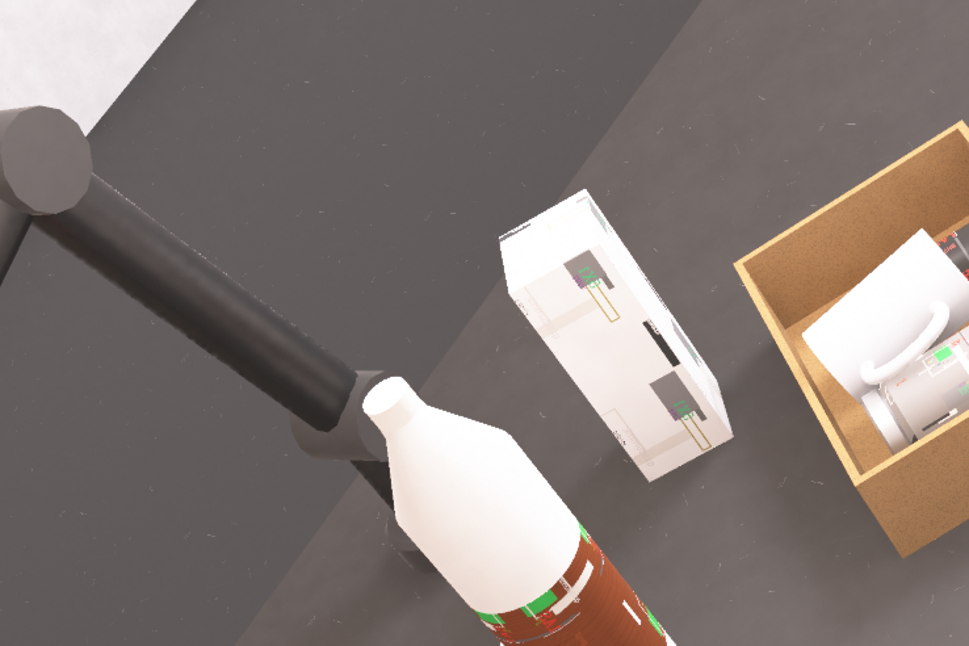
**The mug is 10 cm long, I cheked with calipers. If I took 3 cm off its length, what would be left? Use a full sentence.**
That would be 7 cm.

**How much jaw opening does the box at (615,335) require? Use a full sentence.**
The physical width of the box at (615,335) comes out to 8 cm.

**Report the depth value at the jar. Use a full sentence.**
The jar has a depth from the camera of 135 cm.

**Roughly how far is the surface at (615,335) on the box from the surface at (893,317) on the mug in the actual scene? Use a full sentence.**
As the crow flies, the surface at (615,335) on the box to the surface at (893,317) on the mug is 19 cm.

